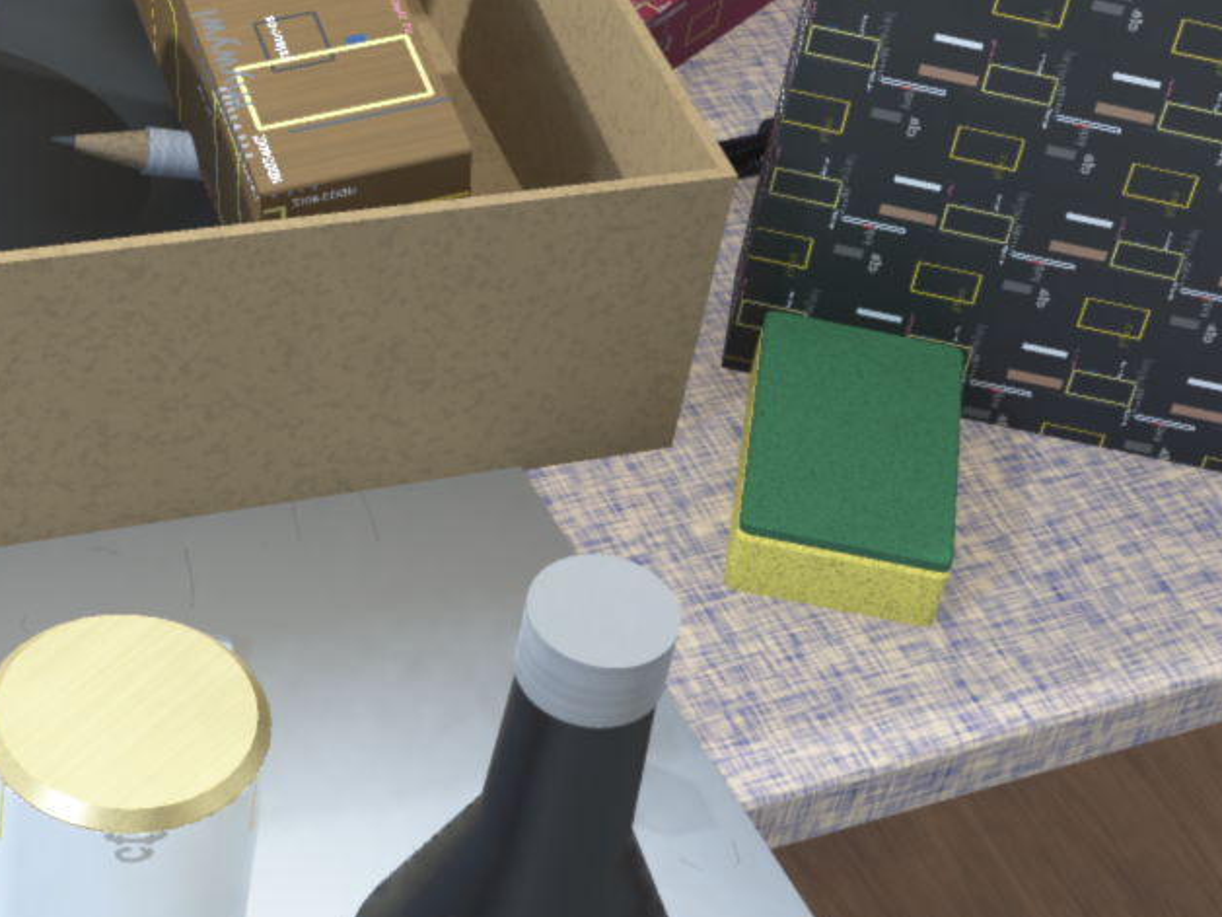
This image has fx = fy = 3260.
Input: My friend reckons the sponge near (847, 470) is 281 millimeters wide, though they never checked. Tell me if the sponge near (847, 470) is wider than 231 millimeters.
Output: Nope
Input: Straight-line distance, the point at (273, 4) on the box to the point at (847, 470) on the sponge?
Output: 242 millimeters
